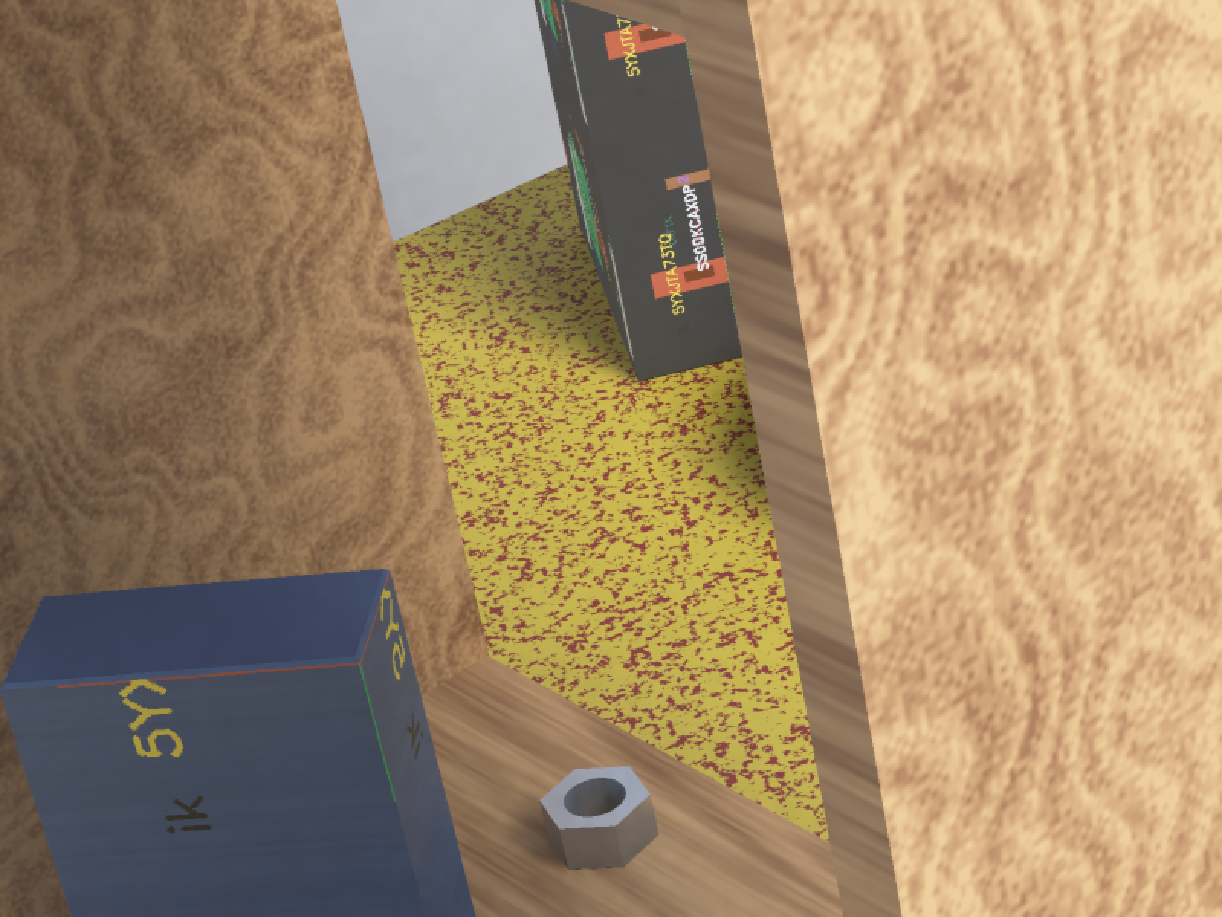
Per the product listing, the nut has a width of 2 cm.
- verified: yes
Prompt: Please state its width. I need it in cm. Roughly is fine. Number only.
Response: 2

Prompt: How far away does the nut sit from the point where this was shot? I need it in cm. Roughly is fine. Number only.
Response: 65

